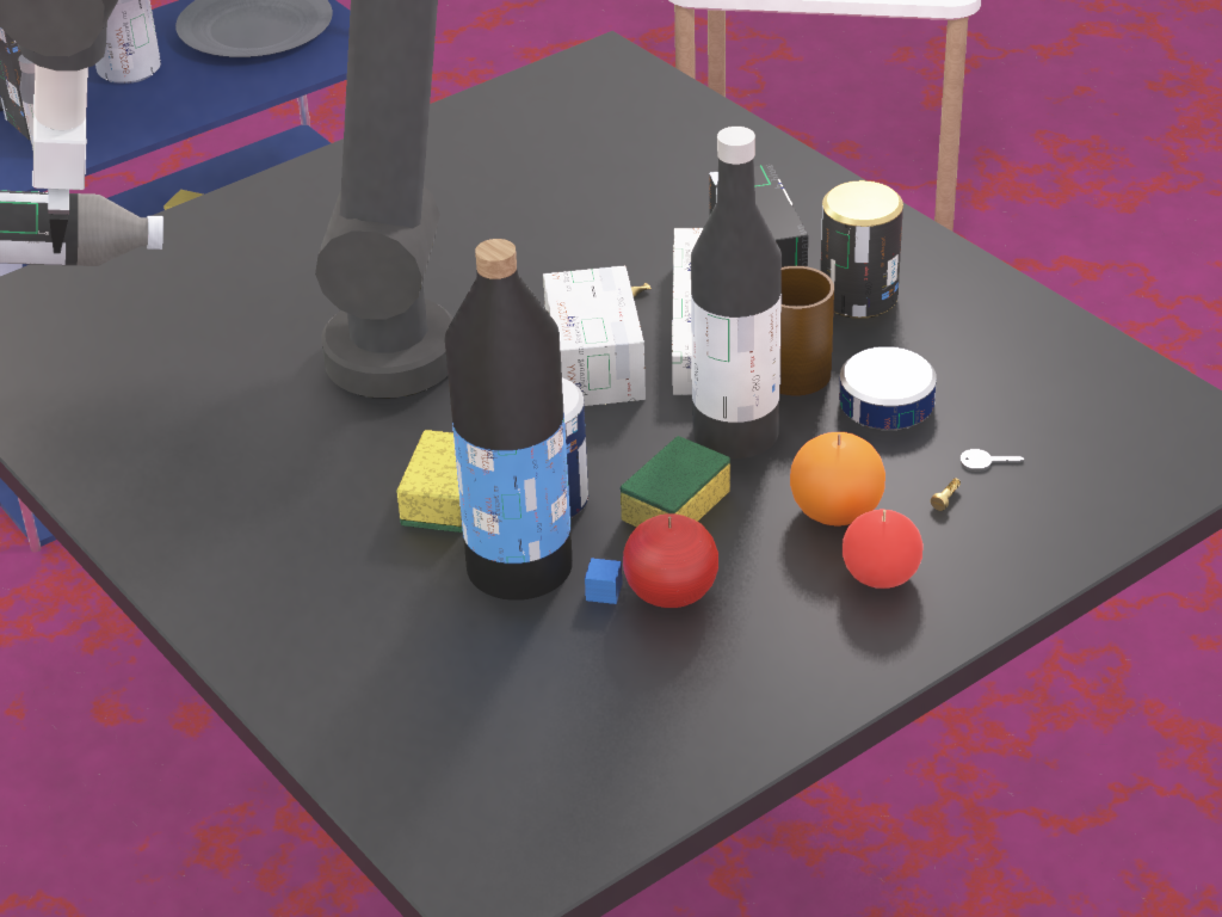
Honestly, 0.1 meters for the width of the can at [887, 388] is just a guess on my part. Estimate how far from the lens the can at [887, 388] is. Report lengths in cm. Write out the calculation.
Physical size ≈ 8.3 cm
Opposite edges: (839, 389), (934, 389)
Size in pixels = 934 - 839 = 95 px
Focal length ≈ 2300 px
Depth = focal length · physical size / size in pixels = 2300 · 8.3 / 95 = 200.9 cm
